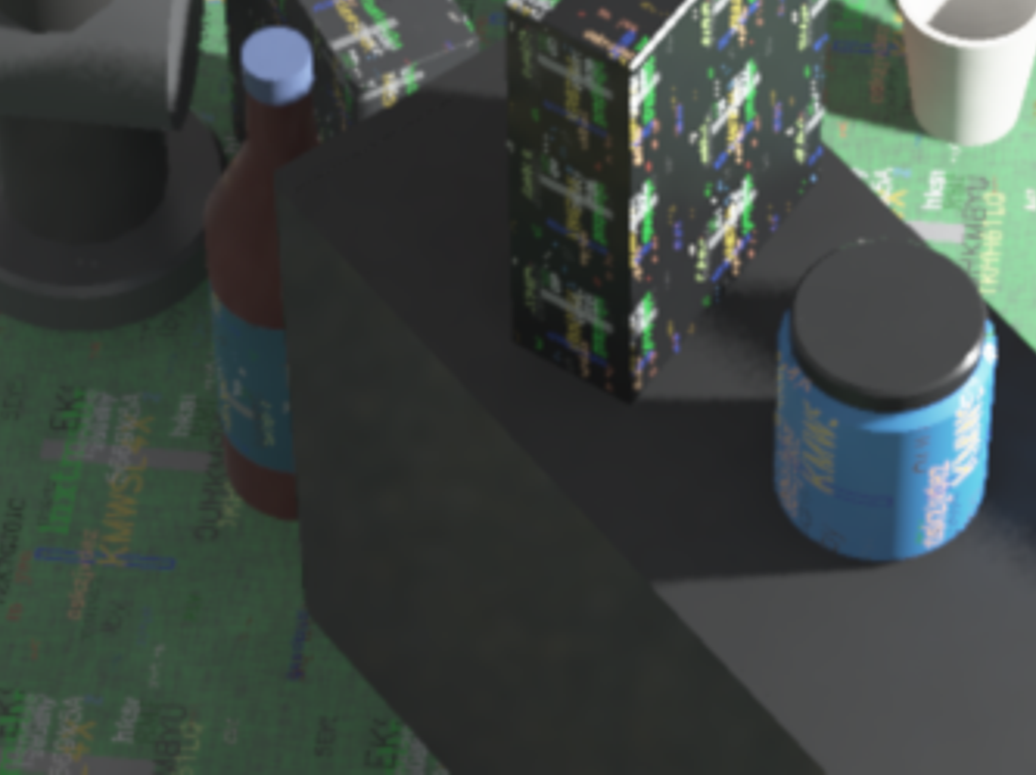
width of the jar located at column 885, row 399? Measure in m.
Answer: Approximately 0.08 m.
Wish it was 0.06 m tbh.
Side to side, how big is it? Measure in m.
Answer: About 0.08 m across.
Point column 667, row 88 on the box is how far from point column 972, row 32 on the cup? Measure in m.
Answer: That's roughly 0.66 m.
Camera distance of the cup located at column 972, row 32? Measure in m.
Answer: Maybe 2.95 m.
